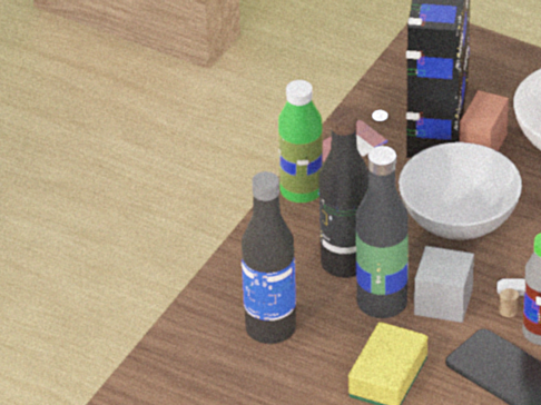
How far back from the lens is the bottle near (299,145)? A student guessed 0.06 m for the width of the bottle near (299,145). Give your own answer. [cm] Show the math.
True size ≈ 5.2 cm
Edge pixels: (278, 141), (322, 141)
Size in pixels = 322 - 278 = 44 px
Focal length ≈ 2990 px
Distance = focal length * true size / size in pixels = 2990 * 5.2 / 44 = 353.4 cm
